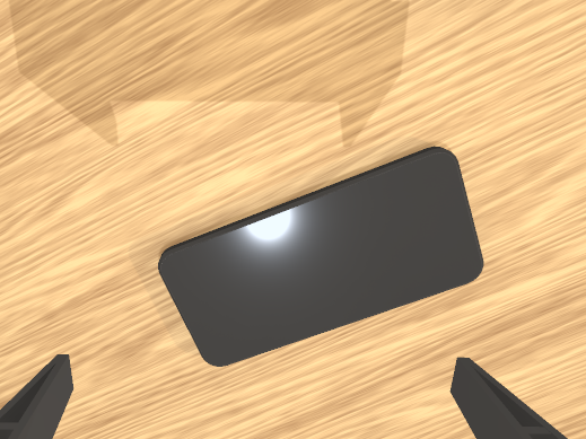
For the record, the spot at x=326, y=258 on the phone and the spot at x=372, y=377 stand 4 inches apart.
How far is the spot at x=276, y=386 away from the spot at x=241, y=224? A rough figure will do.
5 inches
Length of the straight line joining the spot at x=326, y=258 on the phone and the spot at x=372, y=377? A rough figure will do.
4 inches
